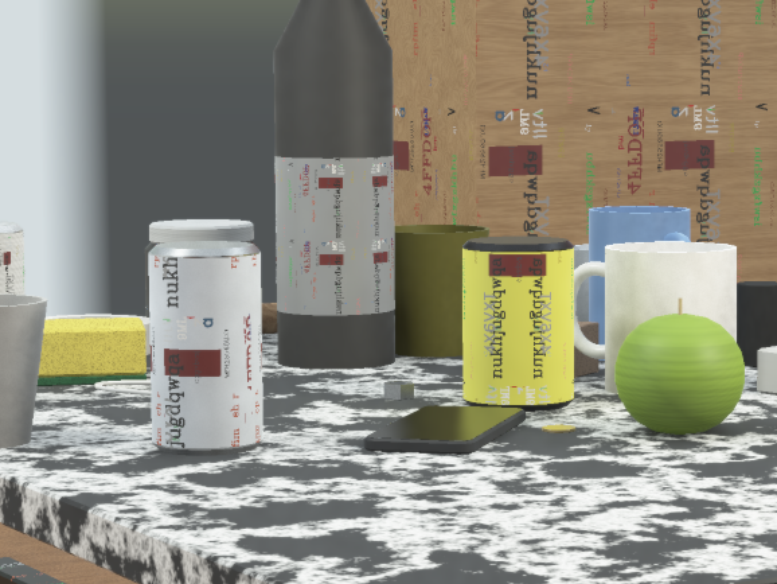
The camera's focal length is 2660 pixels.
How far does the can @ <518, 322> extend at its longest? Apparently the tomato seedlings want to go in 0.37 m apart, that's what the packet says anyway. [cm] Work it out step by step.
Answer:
Distance from the camera ~ 173.7 cm
Edges: (518, 237), (518, 407)
Span in the image = 407 - 237 = 170 px
Physical span = distance from the camera * span in the image / focal length = 173.7 * 170 / 2660 = 11.1 cm
